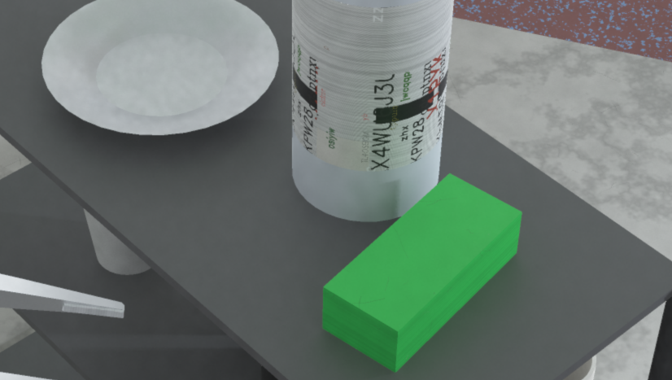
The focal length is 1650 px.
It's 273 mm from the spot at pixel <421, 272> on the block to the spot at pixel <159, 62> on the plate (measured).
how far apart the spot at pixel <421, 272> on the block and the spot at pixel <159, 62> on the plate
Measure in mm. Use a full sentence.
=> Between the spot at pixel <421, 272> on the block and the spot at pixel <159, 62> on the plate, the distance is 273 mm.
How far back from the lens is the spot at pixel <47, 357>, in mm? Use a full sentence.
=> Relative to the camera, the spot at pixel <47, 357> sits at a depth of 1387 mm.
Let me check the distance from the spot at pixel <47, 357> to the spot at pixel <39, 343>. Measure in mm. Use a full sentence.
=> The distance from the spot at pixel <47, 357> to the spot at pixel <39, 343> is 18 mm.
